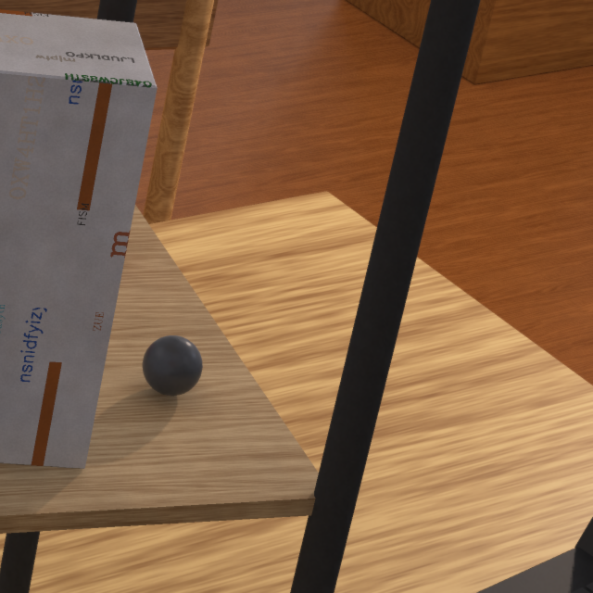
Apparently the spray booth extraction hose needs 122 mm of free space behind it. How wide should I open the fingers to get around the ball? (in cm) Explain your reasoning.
Distance ≈ 117.9 cm
Endpoints: (151, 344), (193, 386)
Span in the image = sqrt((193 - 151)^2 + (386 - 344)^2) = 59 px
Focal length ≈ 2800 px
Physical span = distance * span in the image / focal length = 117.9 * 59 / 2800 = 2.5 cm
